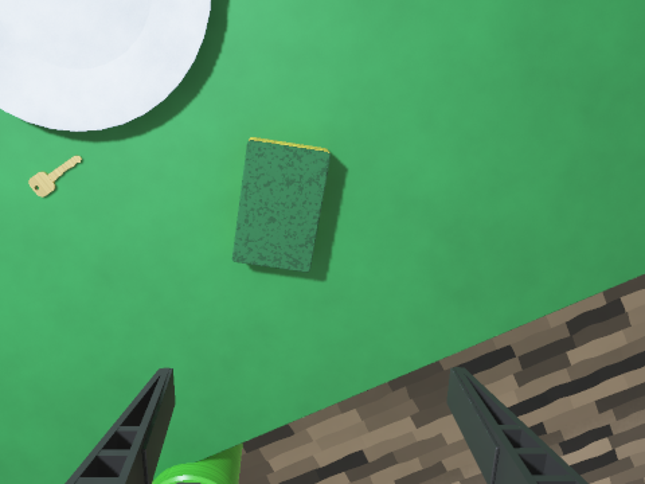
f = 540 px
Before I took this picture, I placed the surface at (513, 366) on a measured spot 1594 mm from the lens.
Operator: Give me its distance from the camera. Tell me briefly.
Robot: The depth is 1594 mm.
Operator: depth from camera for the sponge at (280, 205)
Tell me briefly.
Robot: The depth is 441 mm.
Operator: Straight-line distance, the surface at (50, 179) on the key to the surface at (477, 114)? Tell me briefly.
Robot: 359 mm
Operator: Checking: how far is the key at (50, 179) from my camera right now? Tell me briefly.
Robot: It's 443 mm away.
